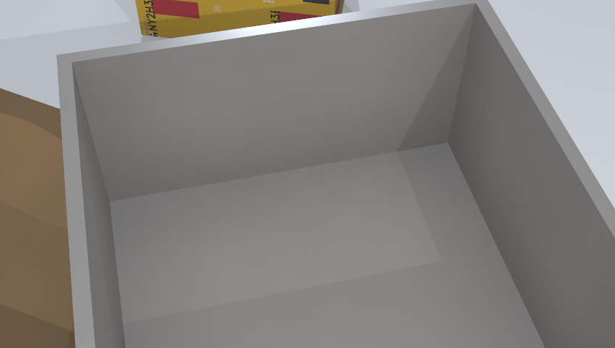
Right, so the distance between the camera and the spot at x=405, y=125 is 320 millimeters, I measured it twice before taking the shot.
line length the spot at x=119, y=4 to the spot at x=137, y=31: 23 millimeters.
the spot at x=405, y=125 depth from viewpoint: 320 millimeters.
